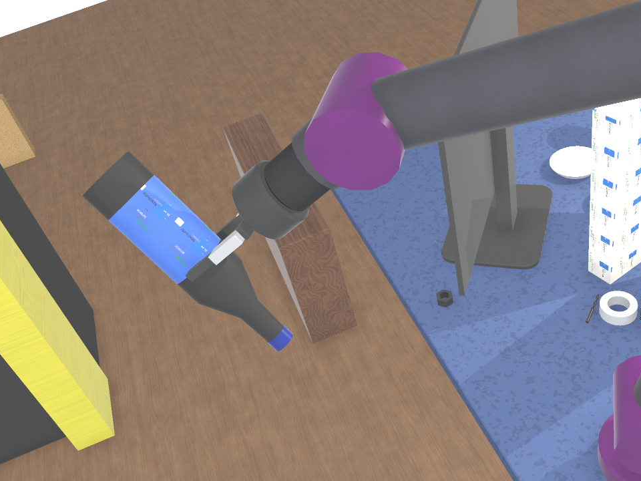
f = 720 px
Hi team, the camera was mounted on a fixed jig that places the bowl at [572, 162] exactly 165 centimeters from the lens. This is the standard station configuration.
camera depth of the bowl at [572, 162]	165 centimeters
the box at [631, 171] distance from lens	122 centimeters
